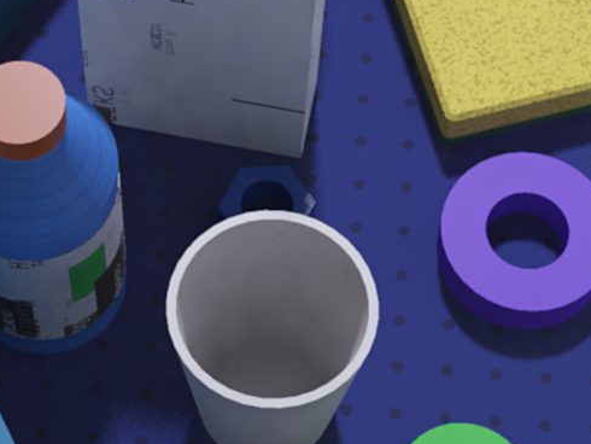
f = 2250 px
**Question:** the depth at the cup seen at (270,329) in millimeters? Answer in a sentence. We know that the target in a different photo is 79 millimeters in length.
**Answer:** Along the camera's viewing axis, the cup seen at (270,329) is 844 millimeters out.

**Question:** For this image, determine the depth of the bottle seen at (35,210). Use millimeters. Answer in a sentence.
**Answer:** The scene depth at the bottle seen at (35,210) is 748 millimeters.

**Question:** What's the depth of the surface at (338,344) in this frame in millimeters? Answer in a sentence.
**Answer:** The surface at (338,344) is at a depth of 814 millimeters.

